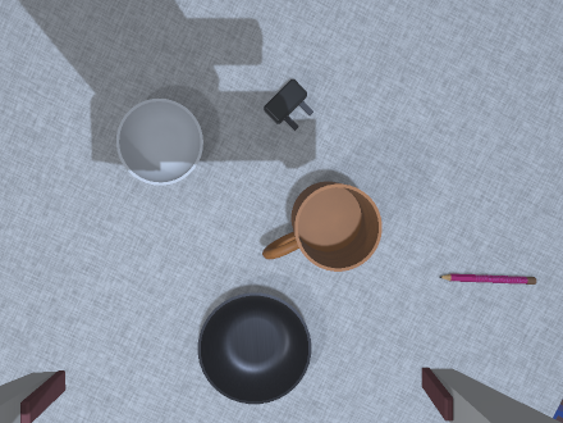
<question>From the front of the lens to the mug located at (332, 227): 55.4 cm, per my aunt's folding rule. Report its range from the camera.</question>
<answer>55.4 cm</answer>
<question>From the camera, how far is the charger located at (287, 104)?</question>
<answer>51.5 cm</answer>
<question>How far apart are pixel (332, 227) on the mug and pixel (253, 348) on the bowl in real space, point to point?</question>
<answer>18.7 cm</answer>
